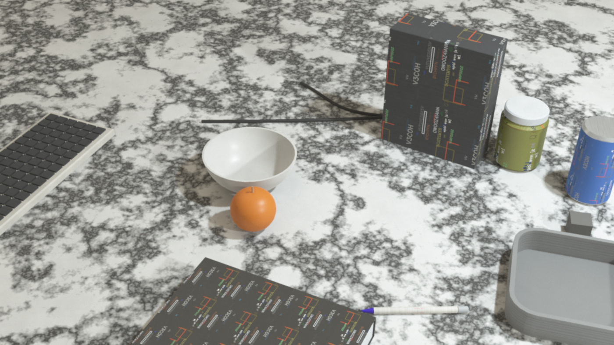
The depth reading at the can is 115 cm.
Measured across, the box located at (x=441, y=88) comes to 17.3 cm.
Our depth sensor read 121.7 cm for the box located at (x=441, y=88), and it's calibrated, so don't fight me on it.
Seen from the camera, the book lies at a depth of 96.5 cm.
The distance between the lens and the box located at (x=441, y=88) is 121.7 cm.
